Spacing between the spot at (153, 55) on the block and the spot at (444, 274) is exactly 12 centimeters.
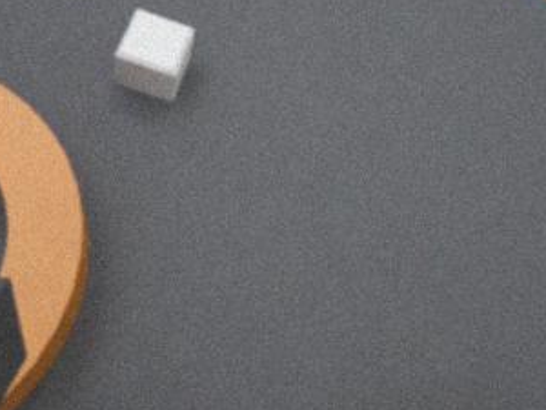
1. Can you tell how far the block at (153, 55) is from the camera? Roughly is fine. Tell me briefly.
The depth is 19 centimeters.
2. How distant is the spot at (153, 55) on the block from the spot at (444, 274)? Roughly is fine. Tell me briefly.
I get 12 centimeters.
